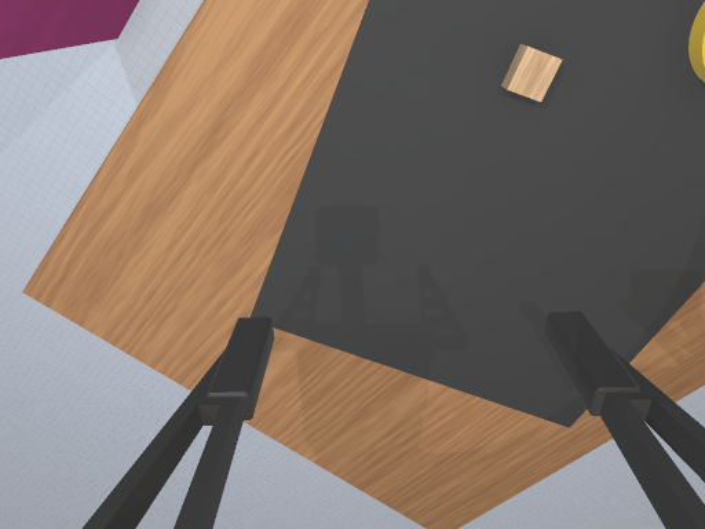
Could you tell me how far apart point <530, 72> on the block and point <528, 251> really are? Approximately 16.6 cm.
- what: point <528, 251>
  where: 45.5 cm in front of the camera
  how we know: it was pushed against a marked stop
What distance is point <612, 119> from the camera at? It's 39.3 cm away.
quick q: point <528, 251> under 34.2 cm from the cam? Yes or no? no
